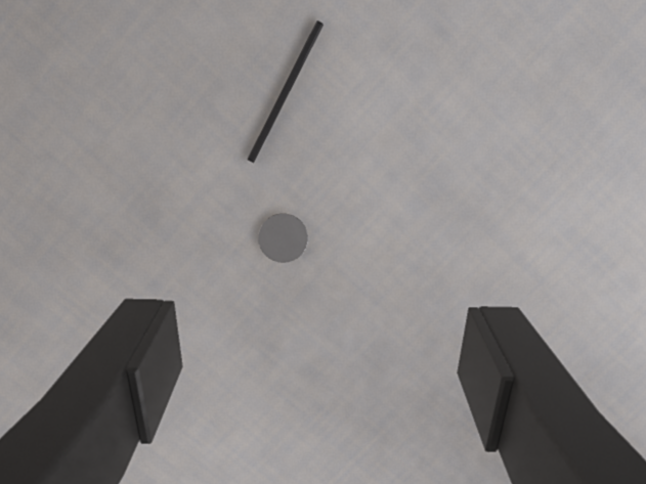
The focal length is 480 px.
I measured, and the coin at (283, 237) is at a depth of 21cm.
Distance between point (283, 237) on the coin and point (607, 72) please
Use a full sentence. In the real scene, point (283, 237) on the coin and point (607, 72) are separated by 15.5cm, point to point.
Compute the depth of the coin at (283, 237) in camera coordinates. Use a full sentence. The range from the camera to the coin at (283, 237) is 21cm.
